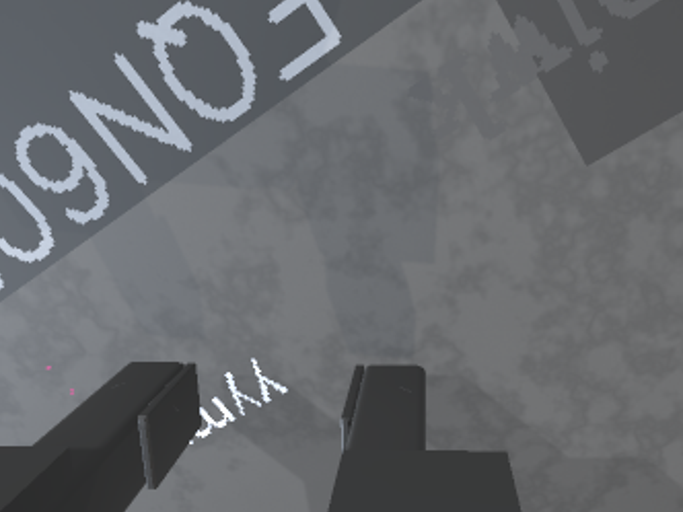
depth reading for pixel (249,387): 14 cm
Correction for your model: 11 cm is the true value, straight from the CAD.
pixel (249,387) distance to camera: 11 cm
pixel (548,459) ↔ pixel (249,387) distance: 6 cm
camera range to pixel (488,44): 8 cm
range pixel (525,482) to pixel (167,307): 7 cm
